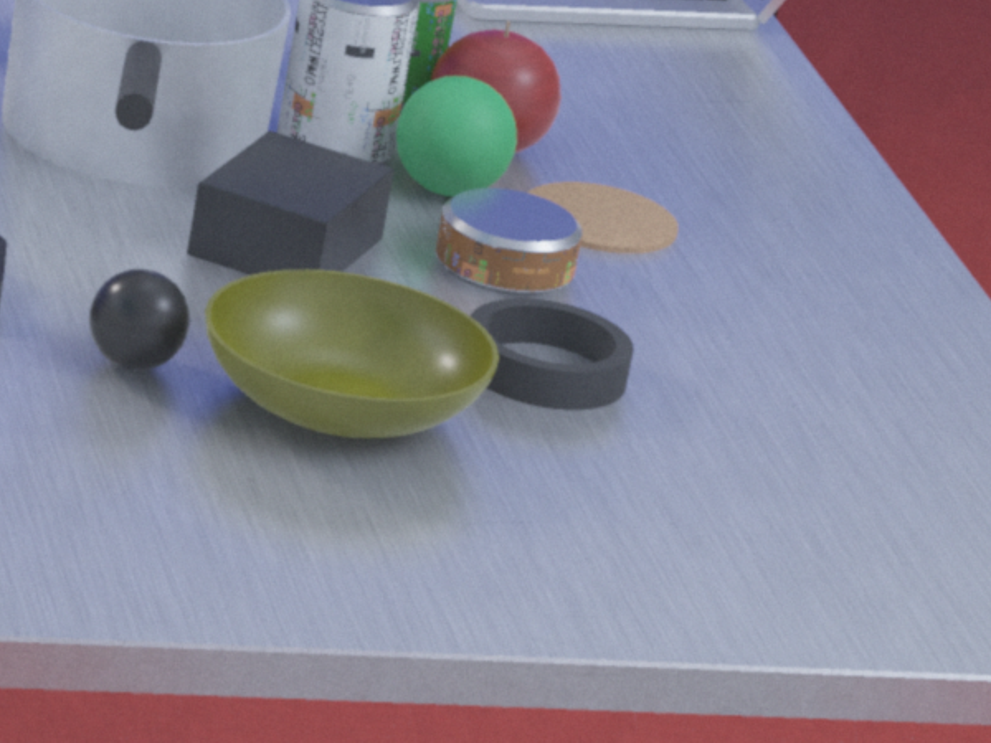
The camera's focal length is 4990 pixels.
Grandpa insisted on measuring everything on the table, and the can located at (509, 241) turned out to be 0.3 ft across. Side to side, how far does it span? 0.3 ft.
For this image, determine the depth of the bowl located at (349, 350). Around 10.3 ft.
